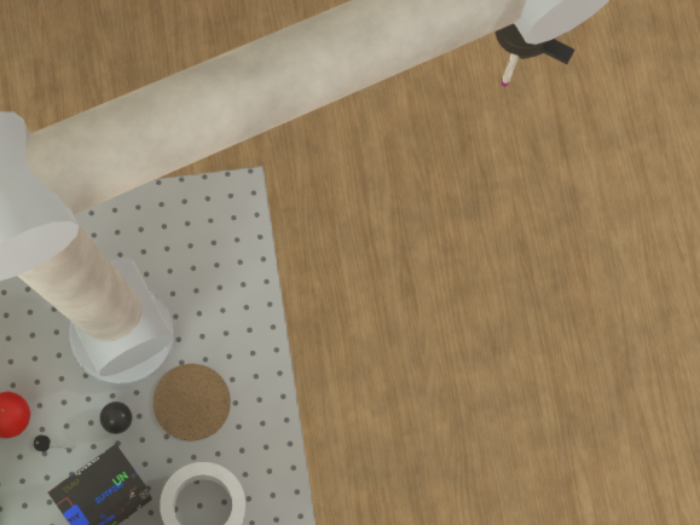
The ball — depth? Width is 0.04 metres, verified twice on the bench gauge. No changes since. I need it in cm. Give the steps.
Actual size ~ 4.0 cm (from the question)
Endpoints: (99, 417), (131, 417)
Size in pixels = 131 - 99 = 32 px
Focal length ~ 1450 px
Depth = focal length * actual size / size in pixels = 1450 * 4.0 / 32 = 181.2 cm
